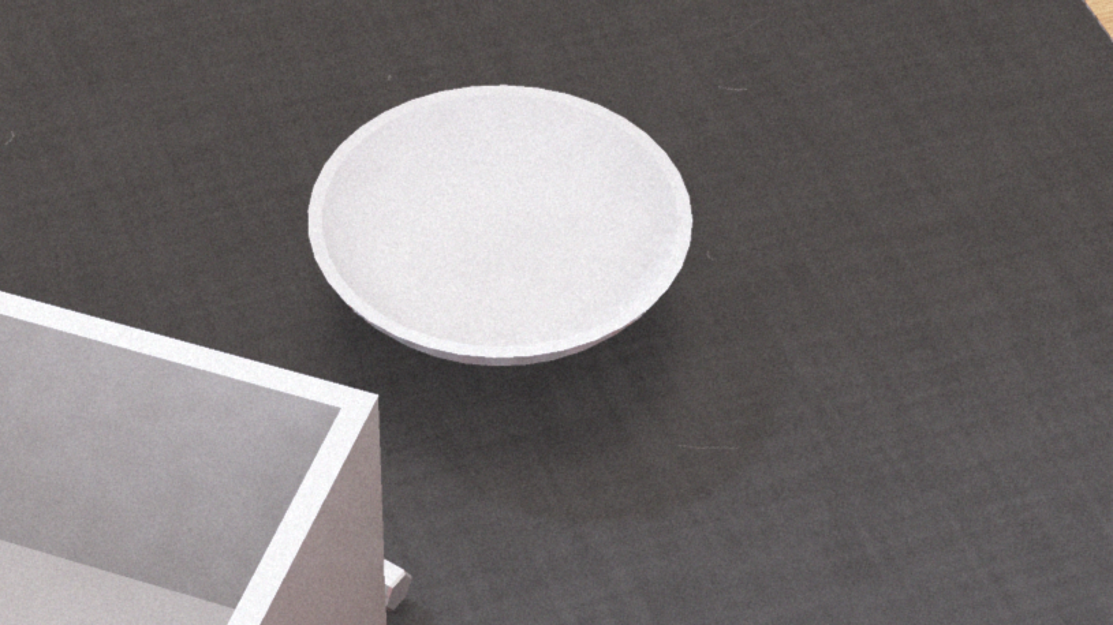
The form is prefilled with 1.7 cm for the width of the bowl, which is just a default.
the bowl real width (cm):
8.4
